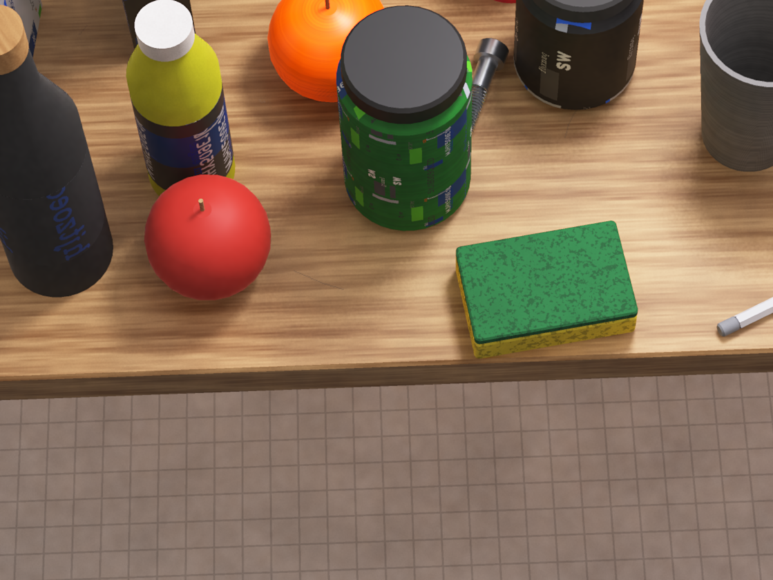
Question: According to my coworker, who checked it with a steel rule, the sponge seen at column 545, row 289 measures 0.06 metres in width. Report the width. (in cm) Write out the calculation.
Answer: Actual size = 6.0 cm (your figure)
There's nothing to calculate: the width is 6.0 cm.
